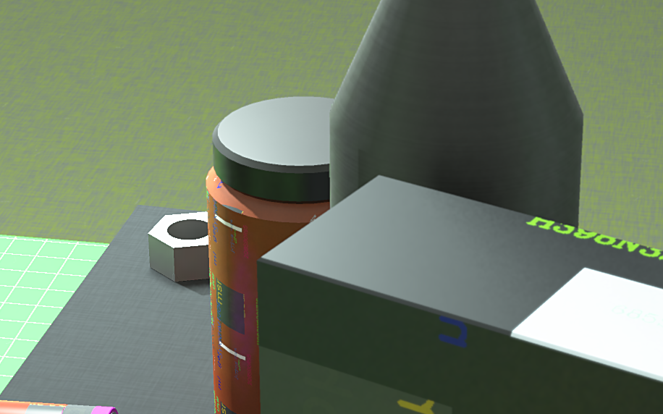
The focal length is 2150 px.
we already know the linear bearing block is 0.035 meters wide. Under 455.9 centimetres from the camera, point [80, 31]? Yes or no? yes
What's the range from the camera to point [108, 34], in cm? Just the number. 368.5
